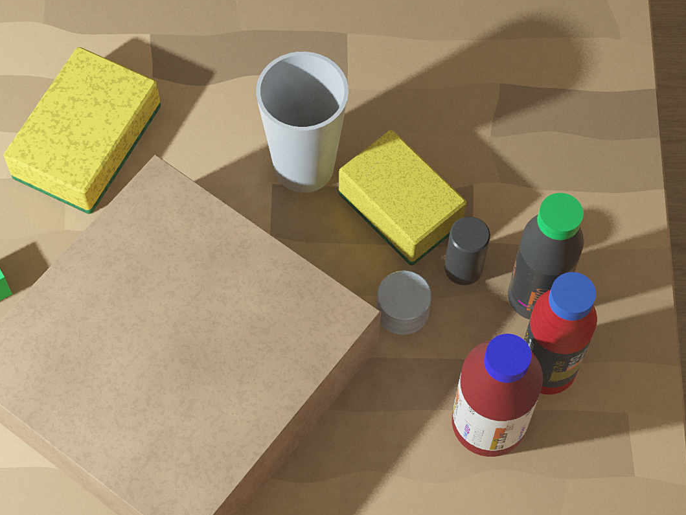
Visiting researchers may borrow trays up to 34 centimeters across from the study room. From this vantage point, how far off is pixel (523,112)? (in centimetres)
124.6
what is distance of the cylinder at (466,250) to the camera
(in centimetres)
112.5
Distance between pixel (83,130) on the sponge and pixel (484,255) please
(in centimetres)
32.6
